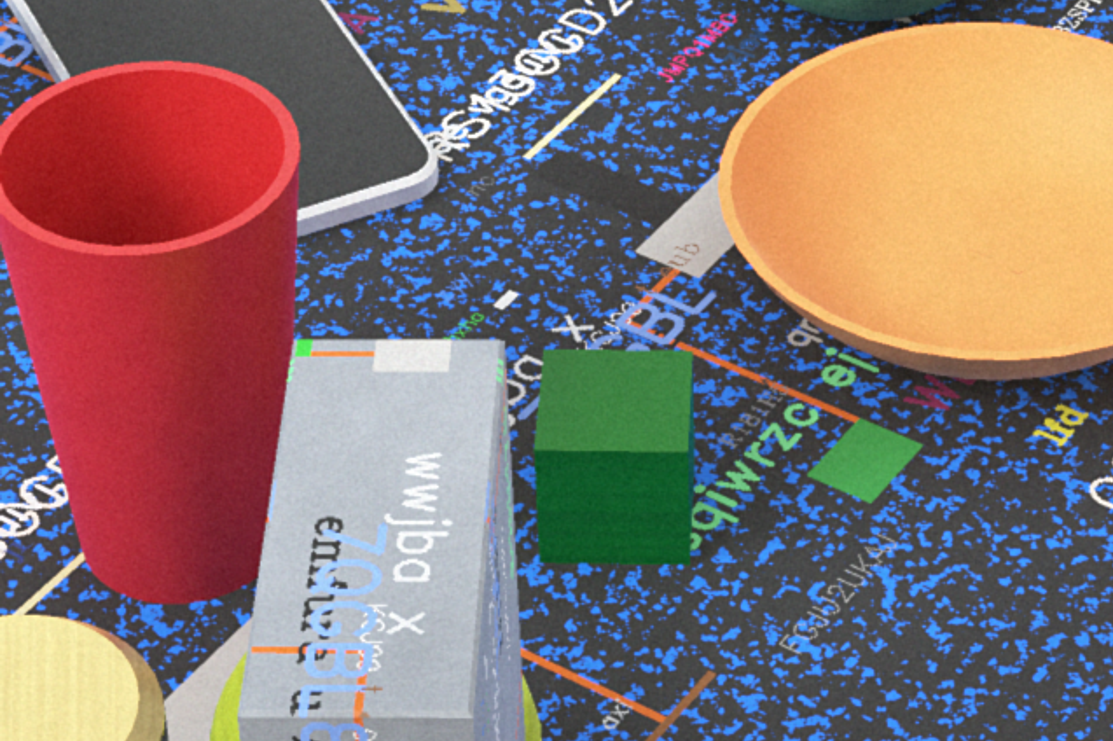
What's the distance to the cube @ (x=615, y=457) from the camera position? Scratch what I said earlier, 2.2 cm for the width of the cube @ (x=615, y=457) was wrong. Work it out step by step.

Real size ≈ 3.5 cm
Edges: (535, 457), (694, 457)
Size in the image = 694 - 535 = 159 px
Focal length ≈ 4110 px
Depth = focal length * real size / size in the image = 4110 * 3.5 / 159 = 90.5 cm
